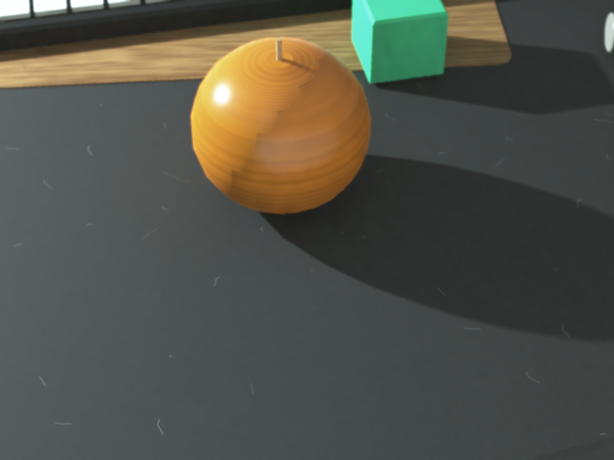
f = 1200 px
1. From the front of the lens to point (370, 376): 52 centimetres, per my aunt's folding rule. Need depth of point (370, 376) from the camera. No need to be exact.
52 centimetres.
